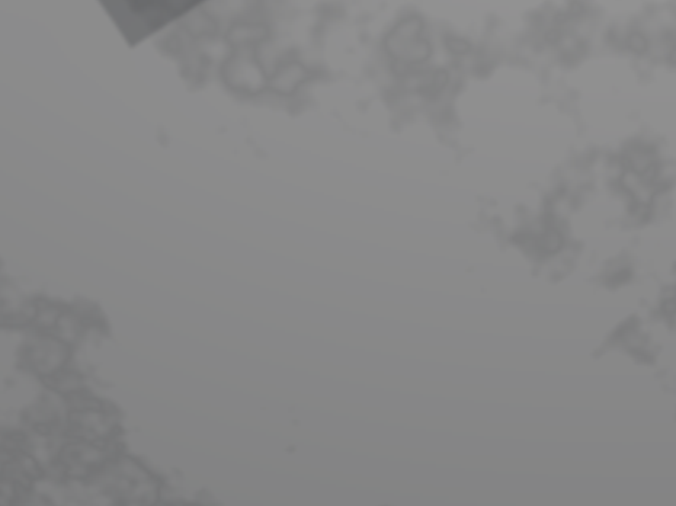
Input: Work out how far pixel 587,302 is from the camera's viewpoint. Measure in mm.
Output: That's 211 millimetres.
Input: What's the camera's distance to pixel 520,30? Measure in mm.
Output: The camera is 193 millimetres from pixel 520,30.
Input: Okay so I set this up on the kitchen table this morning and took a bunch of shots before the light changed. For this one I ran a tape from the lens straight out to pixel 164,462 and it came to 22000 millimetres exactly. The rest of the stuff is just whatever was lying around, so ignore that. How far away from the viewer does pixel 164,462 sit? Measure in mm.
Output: That 22000 millimetres doesn't fit this picture. I'd estimate 230 millimetres.
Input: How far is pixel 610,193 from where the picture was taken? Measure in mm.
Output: Looks like 202 millimetres.
